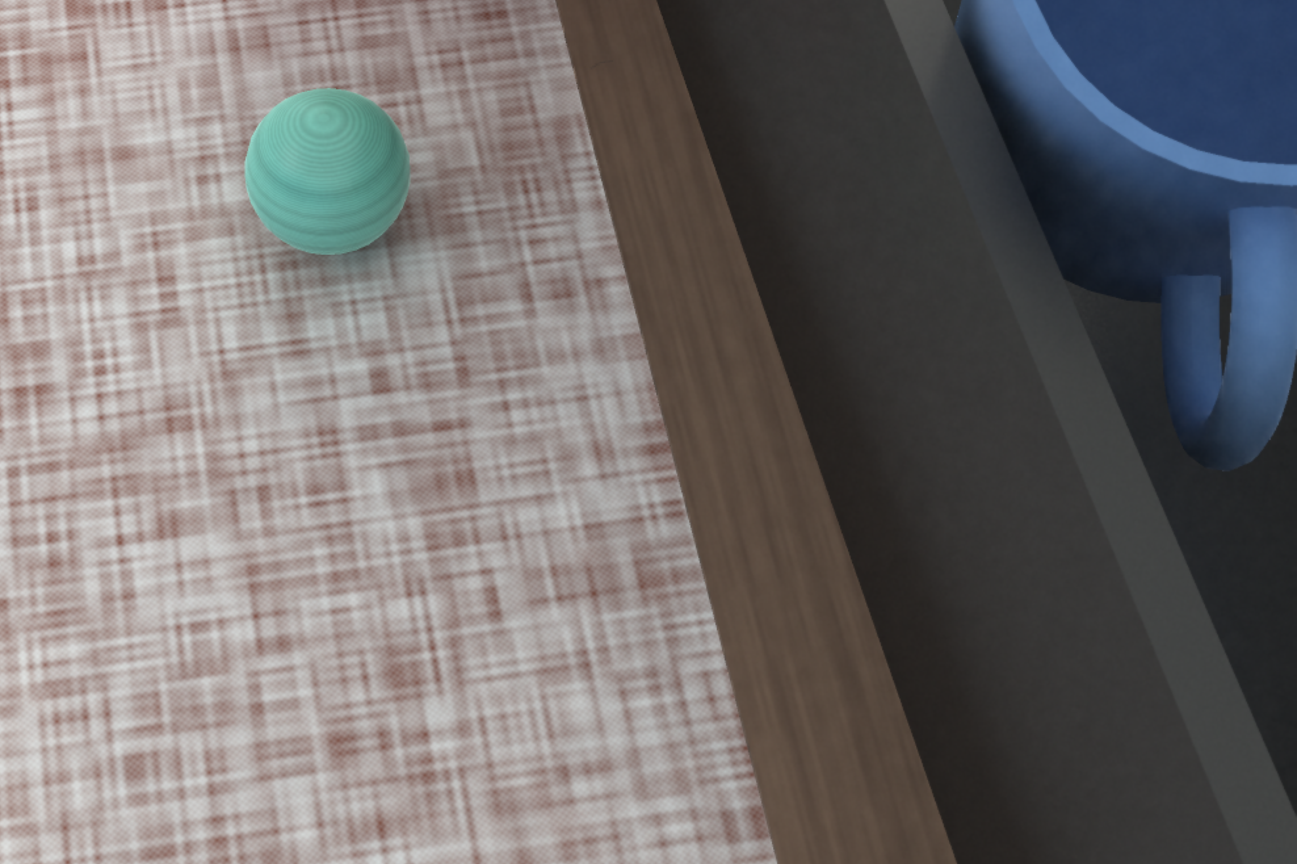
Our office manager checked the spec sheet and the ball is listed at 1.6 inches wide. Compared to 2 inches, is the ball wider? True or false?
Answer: false
